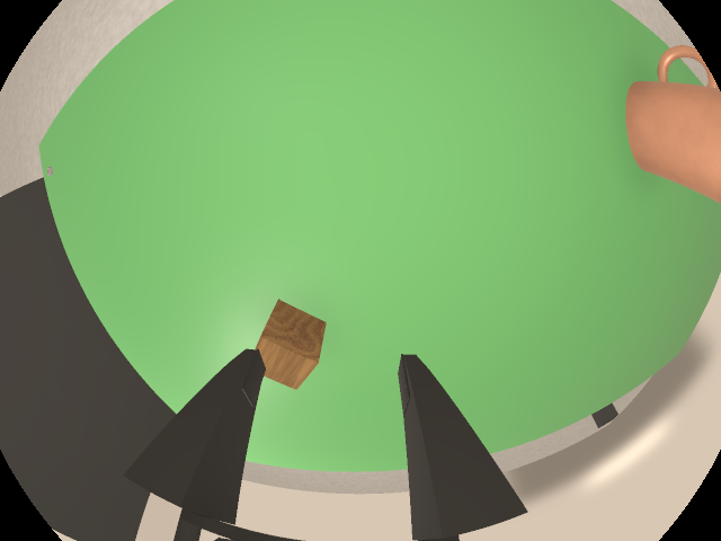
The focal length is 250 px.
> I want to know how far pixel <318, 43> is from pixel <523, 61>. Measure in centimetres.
About 11.6 cm.
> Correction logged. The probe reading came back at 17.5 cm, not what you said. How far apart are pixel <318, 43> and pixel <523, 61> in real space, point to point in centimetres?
I get 17.5 cm.
